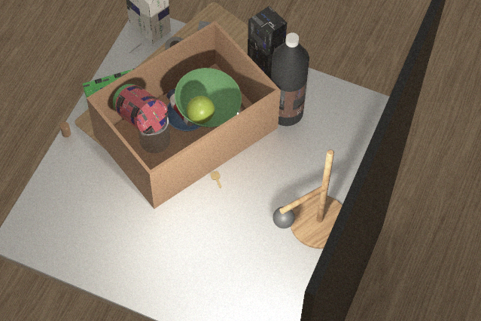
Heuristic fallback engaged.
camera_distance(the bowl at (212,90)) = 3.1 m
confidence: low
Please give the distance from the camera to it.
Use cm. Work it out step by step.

Actual size ≈ 15.5 cm
Edge pixels: (181, 114), (232, 80)
Size in pixels = √((232 − 181)² + (114 − 80)²) = 61 px
Focal length ≈ 1060 px
Distance from the camera = focal length × actual size ÷ size in pixels = 1060 × 15.5 ÷ 61 = 269.3 cm
